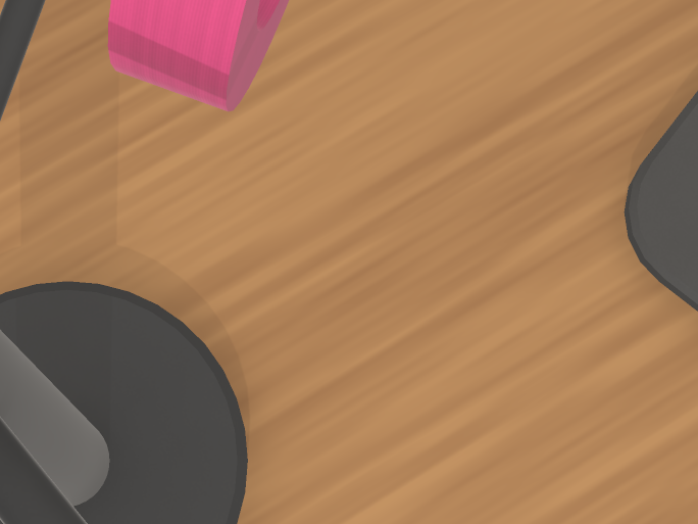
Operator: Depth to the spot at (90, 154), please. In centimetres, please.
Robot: roughly 51.8 cm
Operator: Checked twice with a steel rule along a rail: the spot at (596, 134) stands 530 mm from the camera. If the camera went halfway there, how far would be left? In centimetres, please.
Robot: 26.5 cm
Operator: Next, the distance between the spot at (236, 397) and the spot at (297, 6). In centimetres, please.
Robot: roughly 12.4 cm
